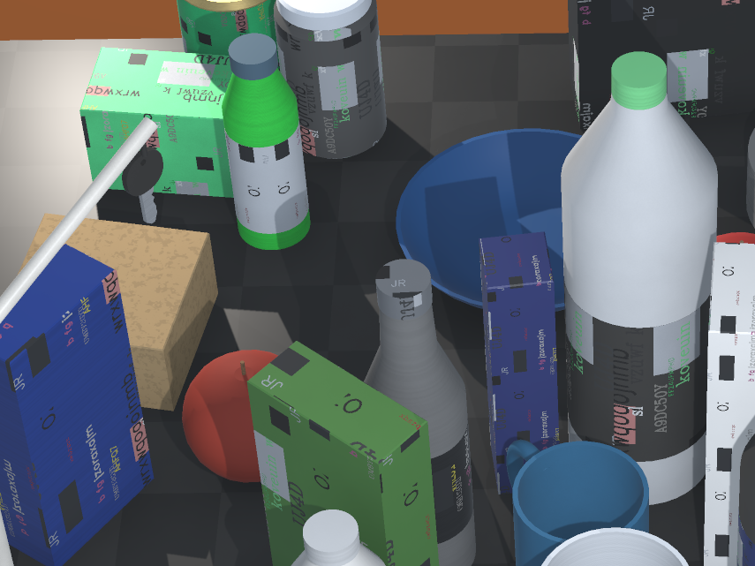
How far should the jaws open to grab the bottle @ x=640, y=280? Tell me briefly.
roughly 0.3 ft
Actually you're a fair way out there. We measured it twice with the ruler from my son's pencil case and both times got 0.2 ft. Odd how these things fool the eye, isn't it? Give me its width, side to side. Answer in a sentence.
You said it's 0.2 ft.
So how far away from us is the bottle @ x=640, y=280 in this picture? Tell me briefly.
4 ft.
